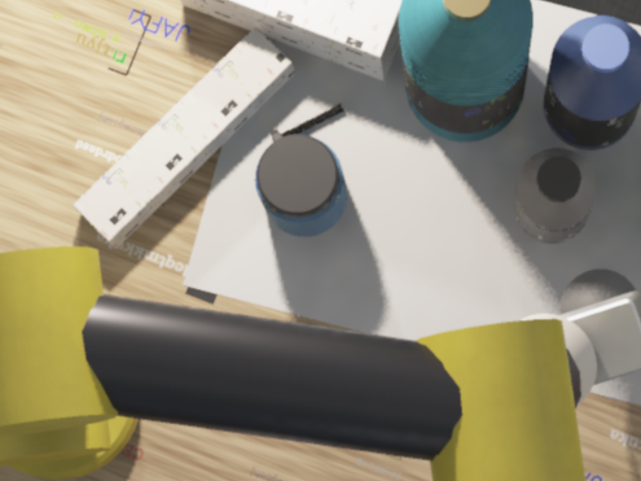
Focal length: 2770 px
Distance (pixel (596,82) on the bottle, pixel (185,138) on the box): 1 foot
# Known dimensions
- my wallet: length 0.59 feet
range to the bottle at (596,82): 6 feet
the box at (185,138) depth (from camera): 7 feet
